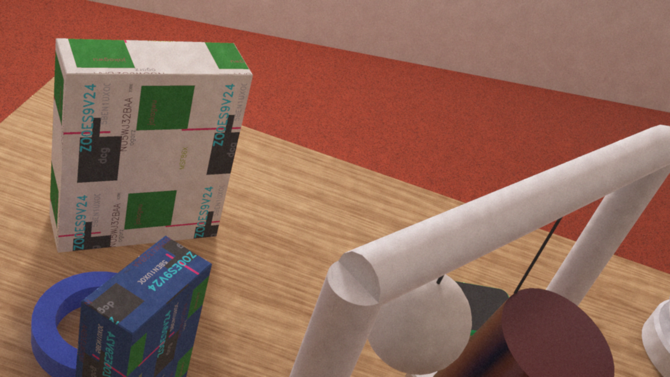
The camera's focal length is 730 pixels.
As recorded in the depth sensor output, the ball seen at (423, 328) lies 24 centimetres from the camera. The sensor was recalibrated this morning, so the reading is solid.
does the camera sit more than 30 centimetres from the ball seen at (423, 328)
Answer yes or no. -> no
